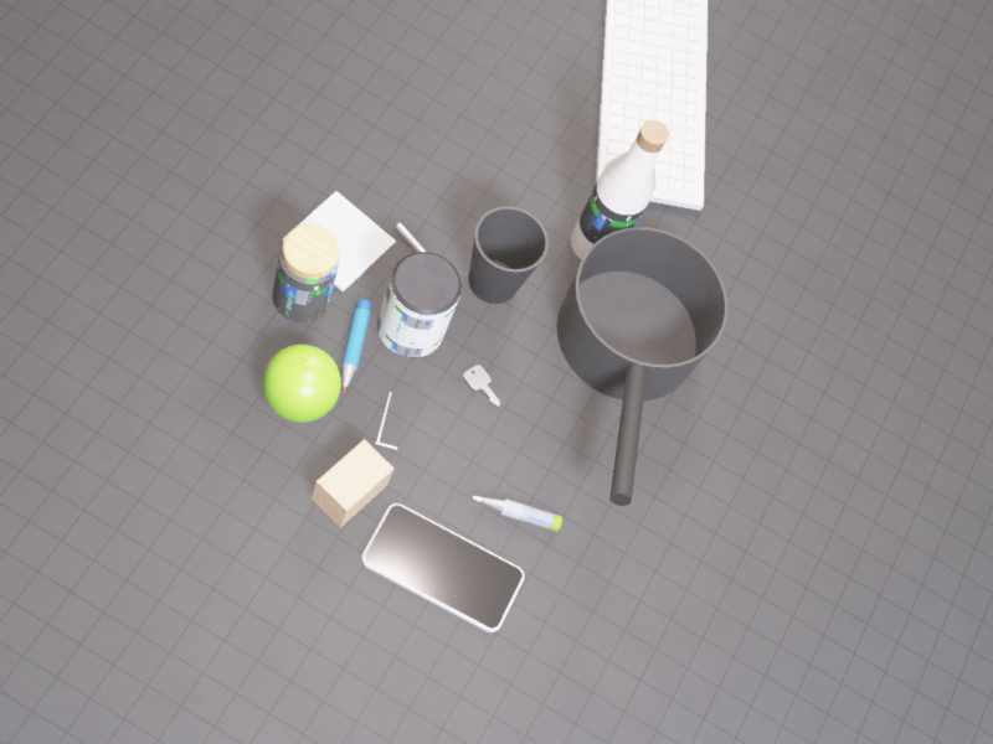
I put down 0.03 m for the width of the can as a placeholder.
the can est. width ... 0.07 m
